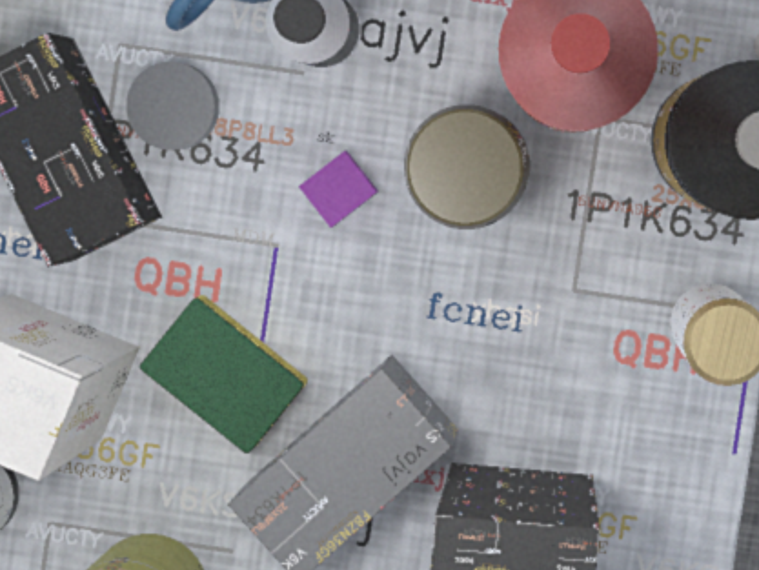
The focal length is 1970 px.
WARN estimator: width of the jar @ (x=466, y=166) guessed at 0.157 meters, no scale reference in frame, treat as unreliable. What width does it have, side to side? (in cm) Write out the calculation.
Depth ~ 120.6 cm
Endpoints: (404, 166), (528, 166)
Apparent span = 528 - 404 = 124 px
Real span = depth * apparent span / focal length = 120.6 * 124 / 1970 = 7.6 cm
